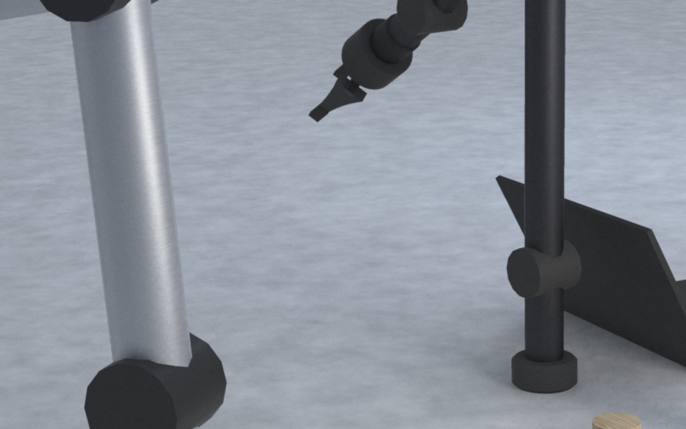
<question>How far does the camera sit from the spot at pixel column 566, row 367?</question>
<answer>Depth: 205 cm.</answer>
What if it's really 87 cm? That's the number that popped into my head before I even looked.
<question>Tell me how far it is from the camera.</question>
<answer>205 cm from the camera.</answer>
